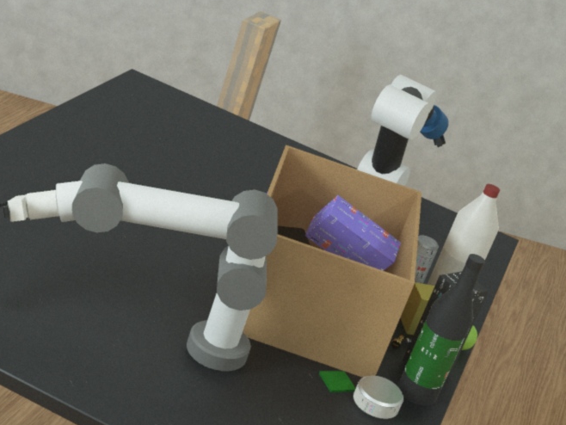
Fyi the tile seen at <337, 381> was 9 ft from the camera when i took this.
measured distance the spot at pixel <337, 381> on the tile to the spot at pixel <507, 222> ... 14 ft
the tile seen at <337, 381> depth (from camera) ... 9 ft
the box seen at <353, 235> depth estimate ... 10 ft
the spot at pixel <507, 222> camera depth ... 22 ft
